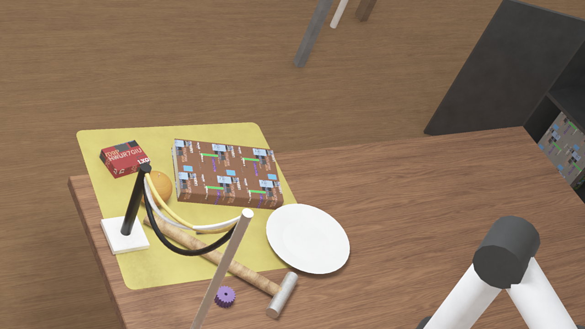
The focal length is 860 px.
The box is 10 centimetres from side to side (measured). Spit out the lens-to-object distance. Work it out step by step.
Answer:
True span = 10.0 cm (from the question)
Edges: (105, 165), (144, 152)
Span in the image = √((144 - 105)² + (165 - 152)²) = 41 px
Distance = focal length · true span / span in the image = 860 · 10.0 / 41 = 209.8 cm
